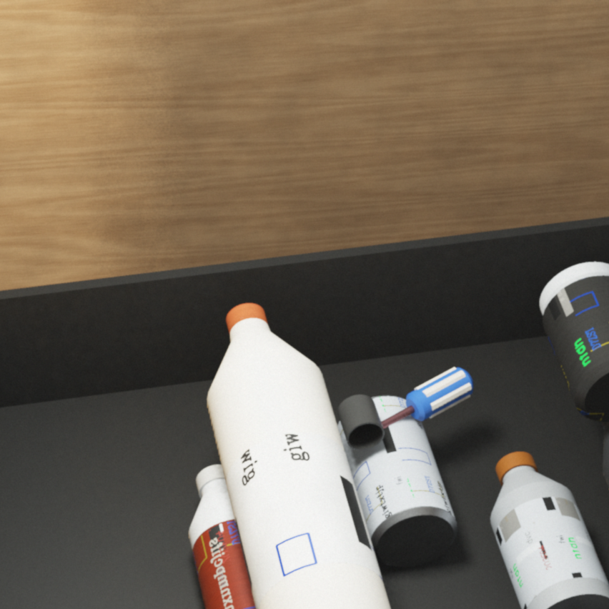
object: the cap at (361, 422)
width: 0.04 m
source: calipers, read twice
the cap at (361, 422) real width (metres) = 0.04
